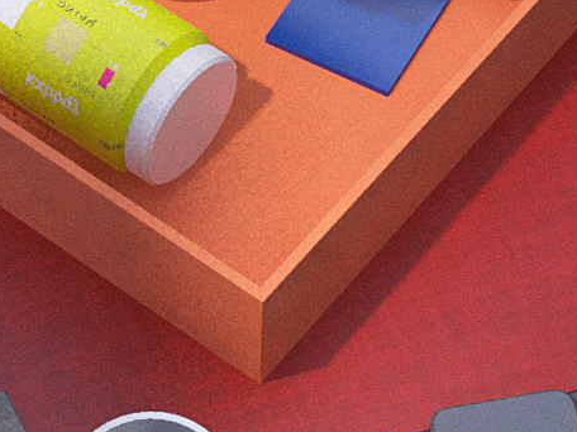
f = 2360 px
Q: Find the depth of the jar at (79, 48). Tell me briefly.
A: The jar at (79, 48) sits 112.7 centimetres from the camera.
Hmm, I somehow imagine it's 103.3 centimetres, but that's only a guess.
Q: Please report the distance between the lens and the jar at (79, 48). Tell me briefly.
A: Seen from the camera, the jar at (79, 48) lies at a depth of 112.7 centimetres.
